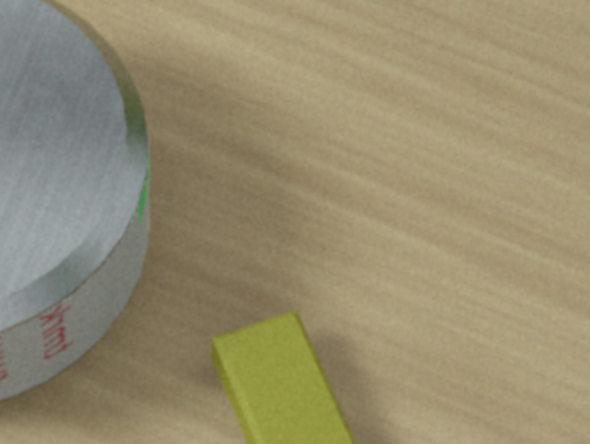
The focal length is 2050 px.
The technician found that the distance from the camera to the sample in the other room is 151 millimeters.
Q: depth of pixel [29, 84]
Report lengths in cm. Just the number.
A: 38.8
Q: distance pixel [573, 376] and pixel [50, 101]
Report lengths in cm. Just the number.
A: 11.5
